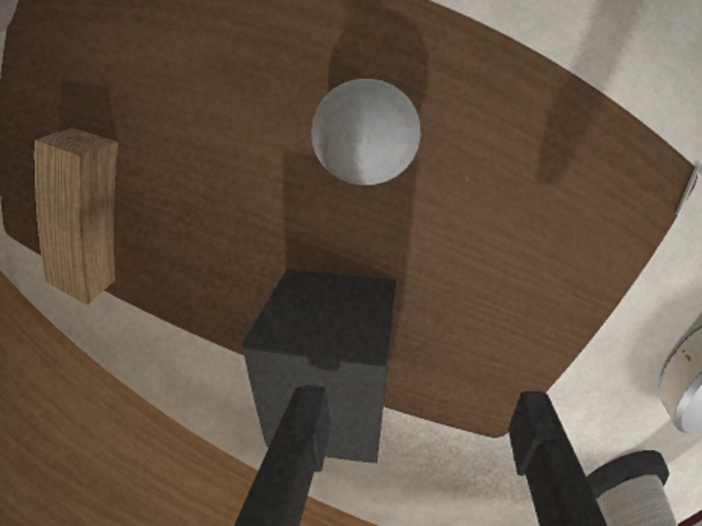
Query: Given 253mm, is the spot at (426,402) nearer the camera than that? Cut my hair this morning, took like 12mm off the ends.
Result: yes
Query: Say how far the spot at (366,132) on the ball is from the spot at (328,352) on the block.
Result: 77mm
